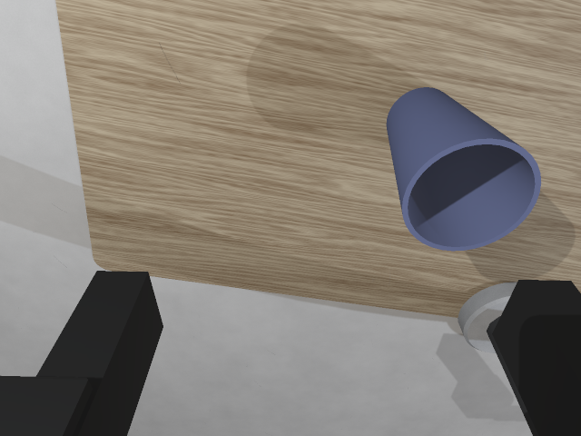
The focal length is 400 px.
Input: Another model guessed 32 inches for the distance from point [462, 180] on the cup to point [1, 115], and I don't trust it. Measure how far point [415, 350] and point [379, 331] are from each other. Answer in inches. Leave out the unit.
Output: 2.2
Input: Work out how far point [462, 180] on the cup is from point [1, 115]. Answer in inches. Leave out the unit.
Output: 13.3
